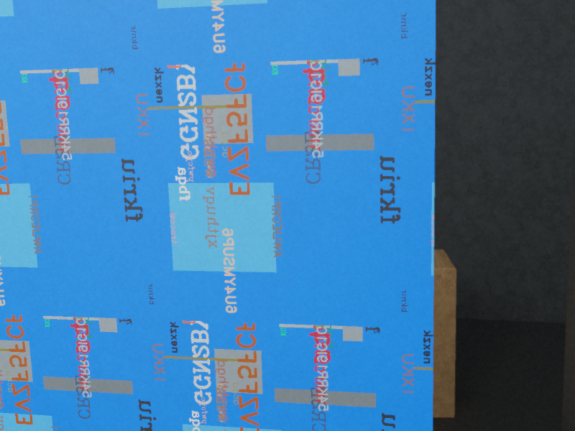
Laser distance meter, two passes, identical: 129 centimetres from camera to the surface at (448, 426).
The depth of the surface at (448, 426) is 129 centimetres.
